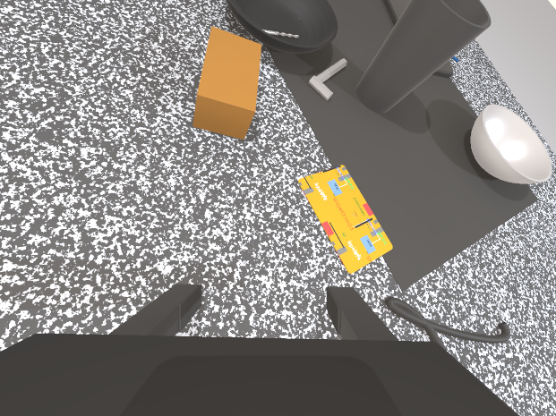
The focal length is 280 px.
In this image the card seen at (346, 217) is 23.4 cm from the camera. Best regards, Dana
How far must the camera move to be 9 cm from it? 14.4 cm.
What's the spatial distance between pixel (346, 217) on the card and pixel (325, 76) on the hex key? Around 15.3 cm.
